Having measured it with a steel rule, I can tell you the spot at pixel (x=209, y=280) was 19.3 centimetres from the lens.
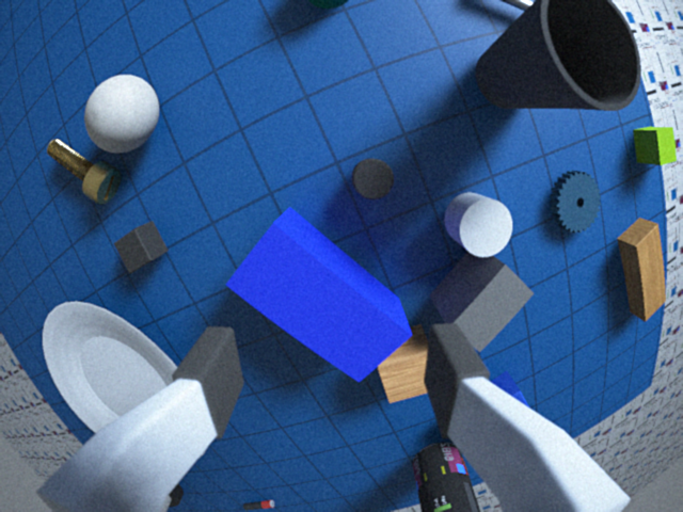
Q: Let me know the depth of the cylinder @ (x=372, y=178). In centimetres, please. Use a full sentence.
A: The camera sees the cylinder @ (x=372, y=178) at a depth of 15.5 cm.
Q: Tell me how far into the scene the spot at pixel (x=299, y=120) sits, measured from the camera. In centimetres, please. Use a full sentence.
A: The camera sees the spot at pixel (x=299, y=120) at a depth of 16.4 cm.
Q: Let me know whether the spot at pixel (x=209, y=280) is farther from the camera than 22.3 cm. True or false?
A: false
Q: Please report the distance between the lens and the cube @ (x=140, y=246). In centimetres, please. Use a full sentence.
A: Seen from the camera, the cube @ (x=140, y=246) lies at a depth of 16.4 cm.
